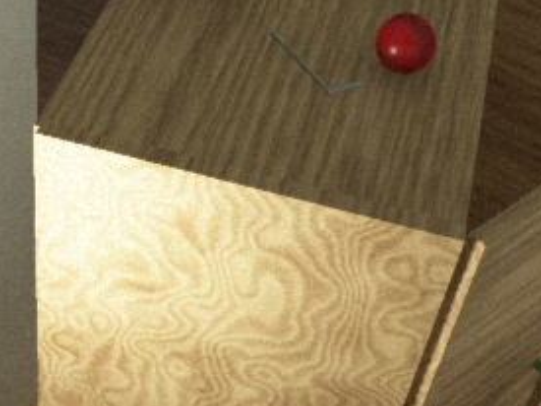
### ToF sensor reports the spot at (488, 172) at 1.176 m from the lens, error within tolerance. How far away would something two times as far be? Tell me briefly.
Going by the figure you gave, it's 2.352 m.

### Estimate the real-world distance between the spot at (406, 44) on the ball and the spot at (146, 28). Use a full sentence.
A string stretched from the spot at (406, 44) on the ball to the spot at (146, 28) would measure 0.186 m.

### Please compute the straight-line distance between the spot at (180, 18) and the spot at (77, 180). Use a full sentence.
A string stretched from the spot at (180, 18) to the spot at (77, 180) would measure 0.164 m.

